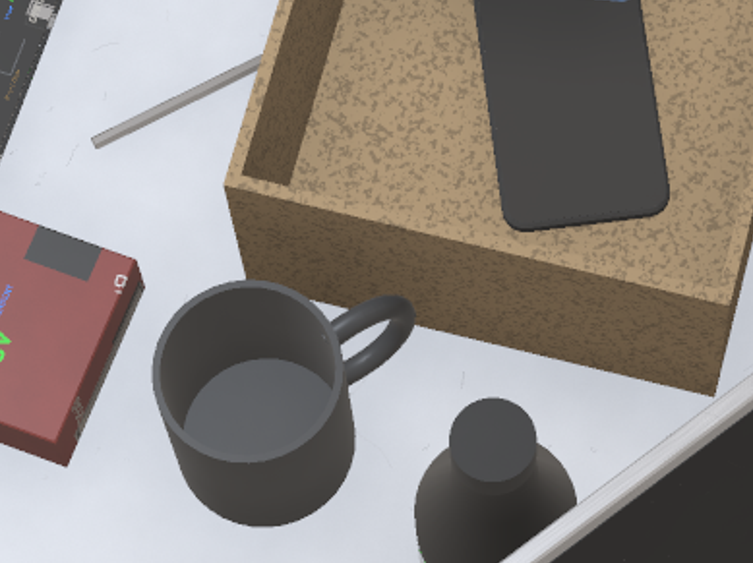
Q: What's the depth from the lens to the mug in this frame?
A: The mug sits about 1.42 metres away.
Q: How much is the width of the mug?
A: My estimate is 0.09 metres.
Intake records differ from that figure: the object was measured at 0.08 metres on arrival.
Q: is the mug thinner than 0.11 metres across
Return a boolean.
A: true
